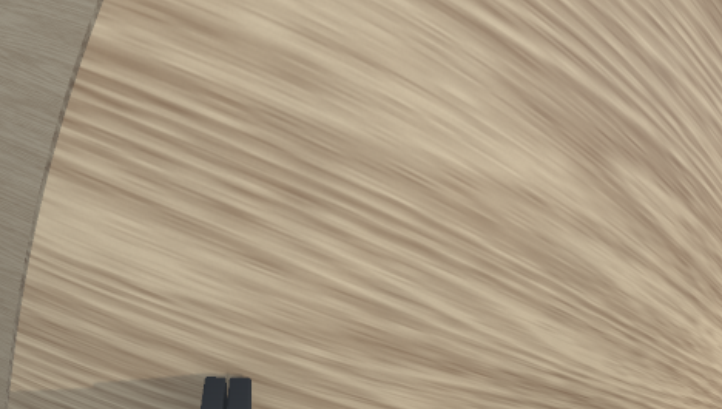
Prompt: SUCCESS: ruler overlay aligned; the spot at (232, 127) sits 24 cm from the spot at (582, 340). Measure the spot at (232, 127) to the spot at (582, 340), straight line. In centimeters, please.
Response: 24 cm

